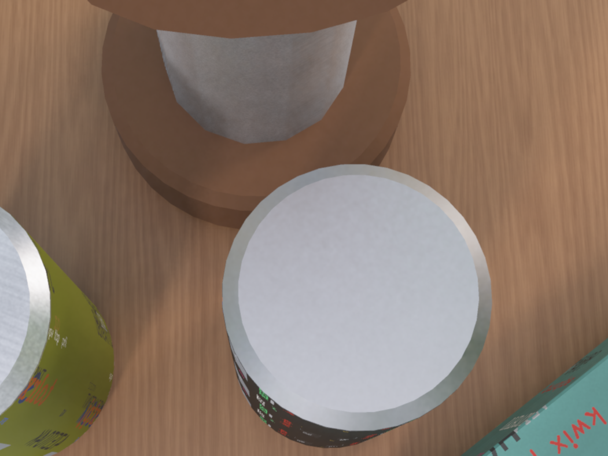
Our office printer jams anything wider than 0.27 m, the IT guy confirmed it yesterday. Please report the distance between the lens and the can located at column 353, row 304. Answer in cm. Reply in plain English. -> Estimated at 25.4 cm.
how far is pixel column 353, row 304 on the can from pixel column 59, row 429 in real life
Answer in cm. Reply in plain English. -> That's roughly 11.6 cm.
